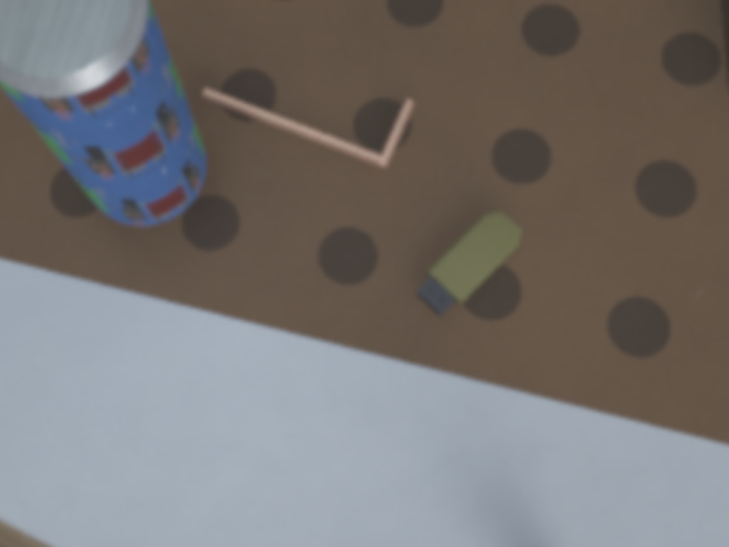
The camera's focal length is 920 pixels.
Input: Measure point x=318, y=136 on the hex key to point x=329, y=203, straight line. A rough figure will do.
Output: 3 centimetres
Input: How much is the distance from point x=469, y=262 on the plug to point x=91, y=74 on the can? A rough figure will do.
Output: 18 centimetres
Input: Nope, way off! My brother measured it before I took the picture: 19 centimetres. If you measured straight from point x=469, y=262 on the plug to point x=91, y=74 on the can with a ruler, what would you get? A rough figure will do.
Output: 19 centimetres
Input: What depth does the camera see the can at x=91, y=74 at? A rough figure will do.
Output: 28 centimetres
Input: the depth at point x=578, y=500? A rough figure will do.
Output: 39 centimetres
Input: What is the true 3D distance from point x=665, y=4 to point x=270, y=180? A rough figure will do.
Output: 20 centimetres
